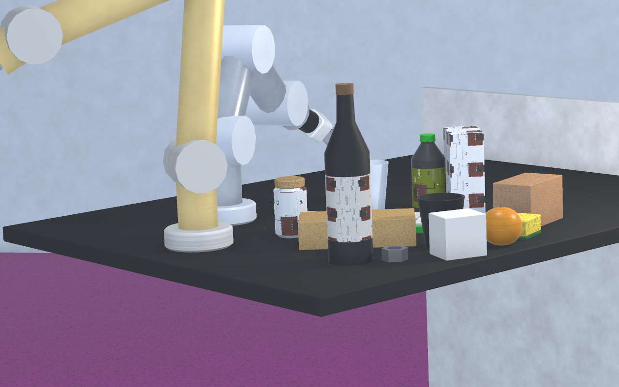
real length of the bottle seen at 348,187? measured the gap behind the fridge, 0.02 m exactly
approximately 0.3 m

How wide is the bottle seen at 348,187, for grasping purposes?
approximately 0.07 m

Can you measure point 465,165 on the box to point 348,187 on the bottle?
approximately 0.45 m

